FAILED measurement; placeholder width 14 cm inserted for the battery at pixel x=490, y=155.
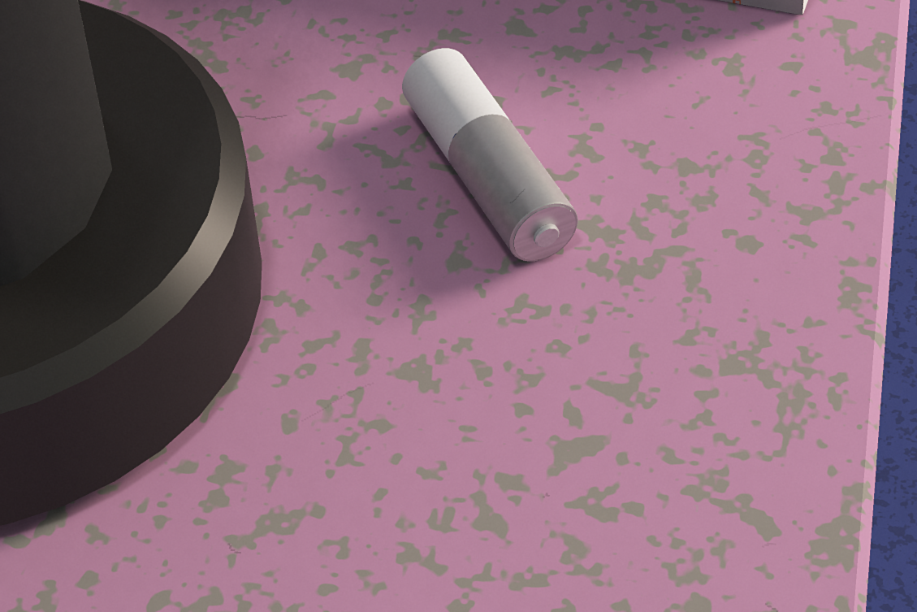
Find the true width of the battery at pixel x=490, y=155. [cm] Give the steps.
Distance from the camera ≈ 46.7 cm
Endpoints: (459, 175), (518, 133)
Span in pixels = √((518 − 459)² + (175 − 133)²) = 72 px
Focal length ≈ 2440 px
Physical span = distance from the camera × span in pixels / focal length = 46.7 × 72 / 2440 = 1.4 cm
